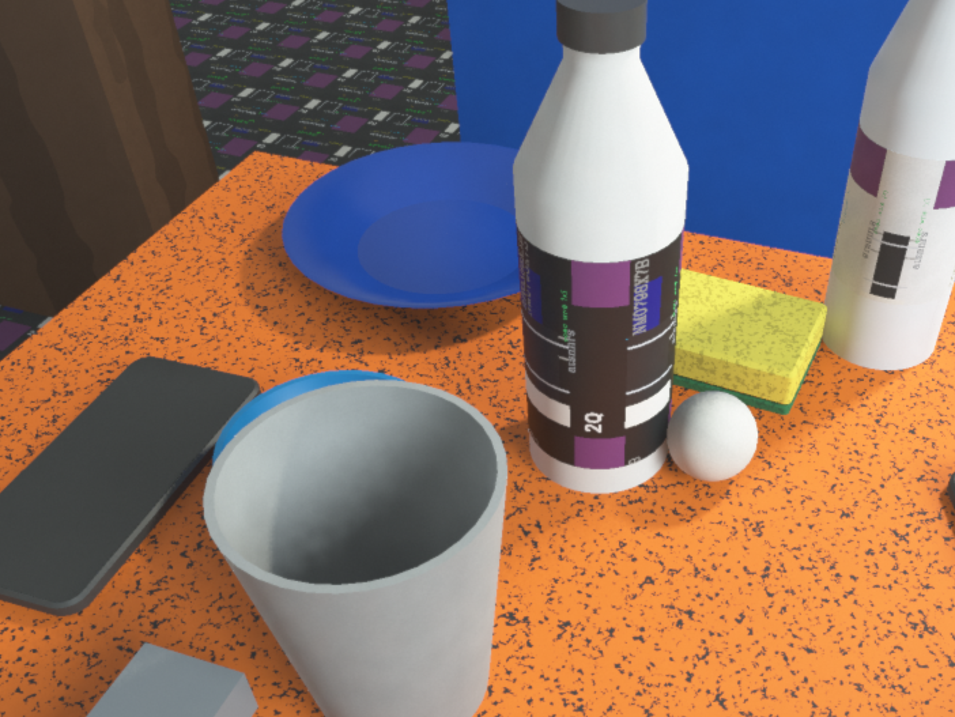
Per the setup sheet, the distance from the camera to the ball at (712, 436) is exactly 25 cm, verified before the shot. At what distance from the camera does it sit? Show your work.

Distance = 25.0 cm (as stated)
No estimate is needed, so the answer is 25.0 cm.
